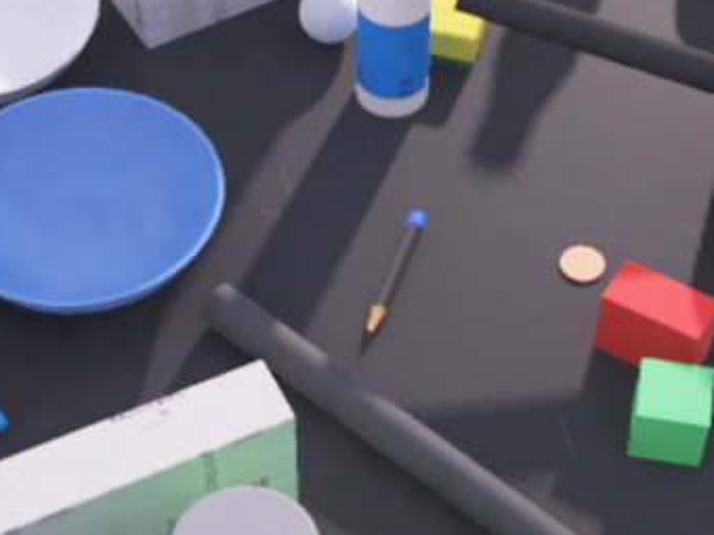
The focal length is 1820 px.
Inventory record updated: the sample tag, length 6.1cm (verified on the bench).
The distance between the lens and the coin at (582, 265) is 108.1cm.
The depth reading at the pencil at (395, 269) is 106.9cm.
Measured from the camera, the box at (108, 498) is 87.7cm away.
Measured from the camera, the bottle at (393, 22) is 109.8cm away.
